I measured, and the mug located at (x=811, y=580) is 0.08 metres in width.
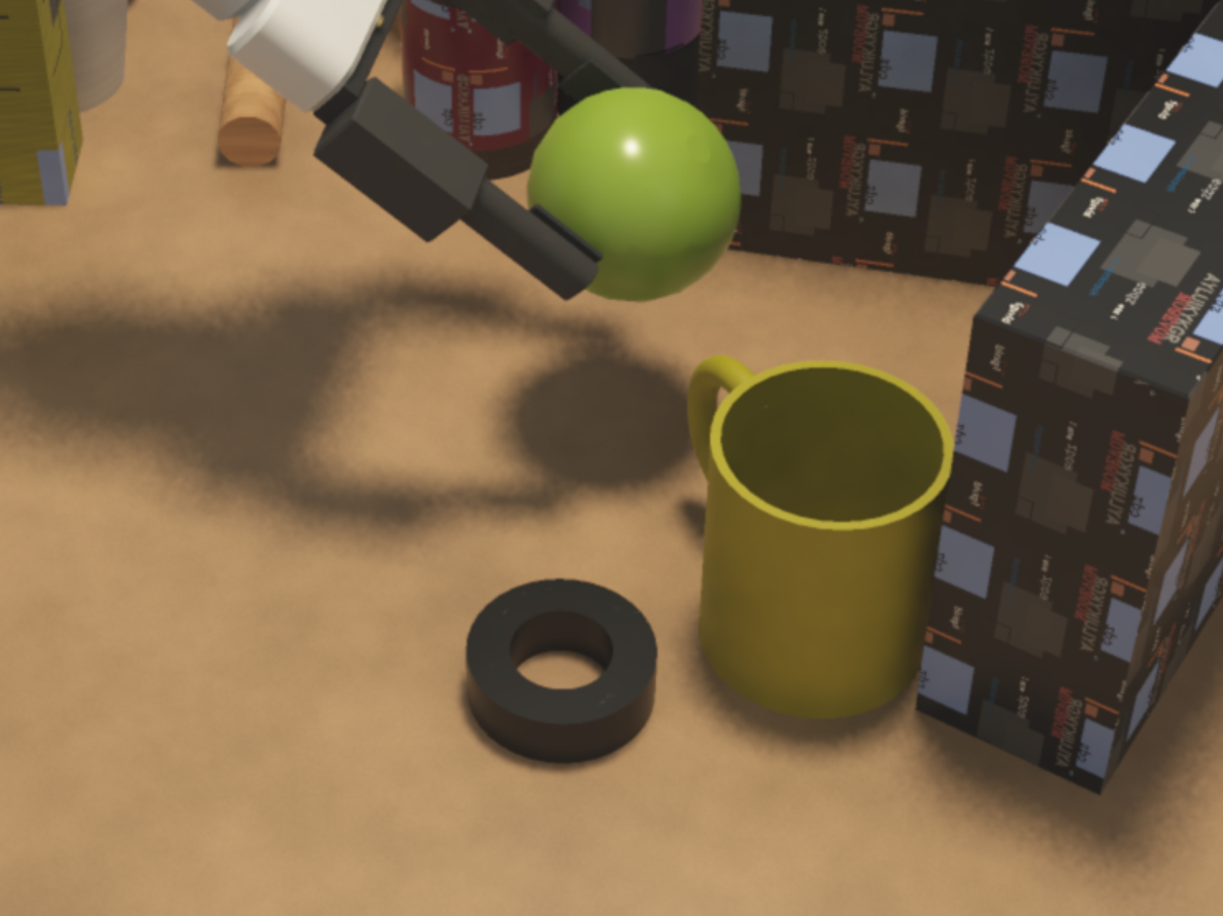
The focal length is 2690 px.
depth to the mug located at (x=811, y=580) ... 0.92 metres.
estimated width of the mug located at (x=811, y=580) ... 0.08 metres.
